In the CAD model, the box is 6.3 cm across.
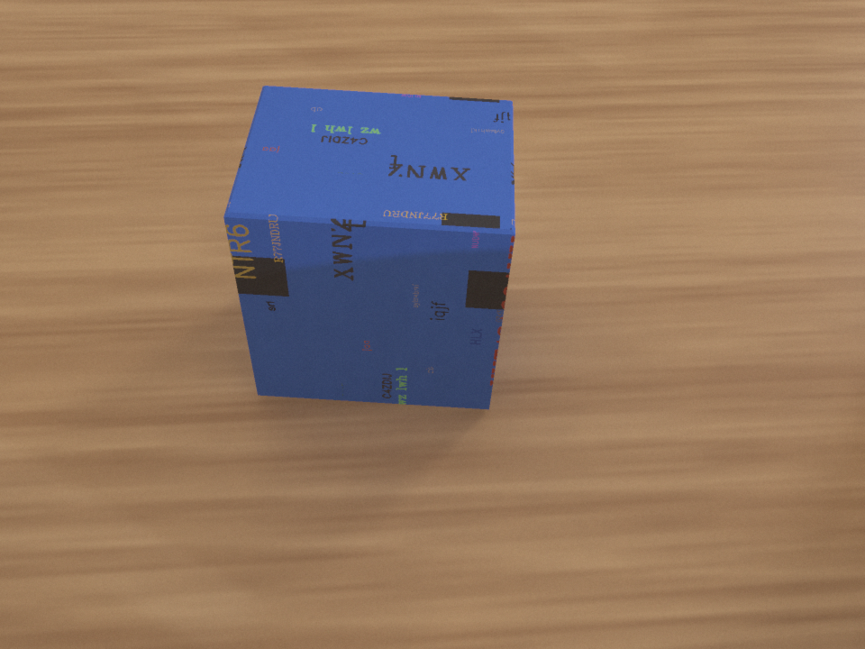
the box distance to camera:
19.5 cm
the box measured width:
6.3 cm
